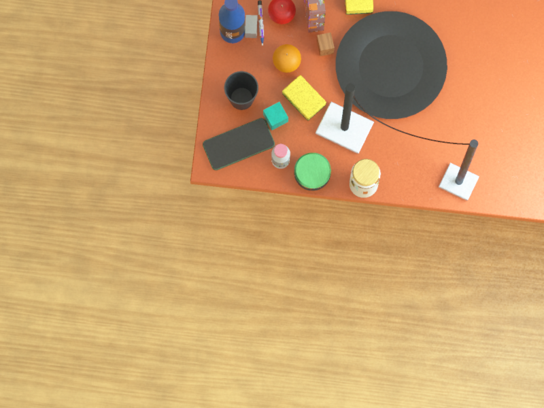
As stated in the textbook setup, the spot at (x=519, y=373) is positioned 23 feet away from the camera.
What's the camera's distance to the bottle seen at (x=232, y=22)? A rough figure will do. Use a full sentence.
Relative to the camera, the bottle seen at (x=232, y=22) sits at a depth of 20 feet.
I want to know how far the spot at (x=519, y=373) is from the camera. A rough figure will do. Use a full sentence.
The spot at (x=519, y=373) is at a depth of 23 feet.
